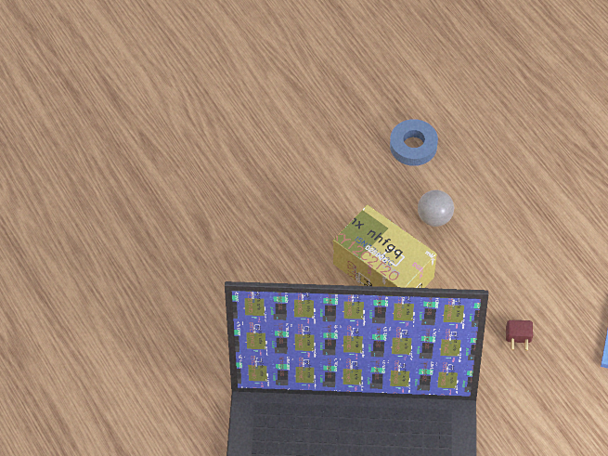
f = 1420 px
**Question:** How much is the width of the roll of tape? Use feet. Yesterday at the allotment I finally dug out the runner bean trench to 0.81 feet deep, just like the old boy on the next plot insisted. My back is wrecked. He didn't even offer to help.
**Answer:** 0.2

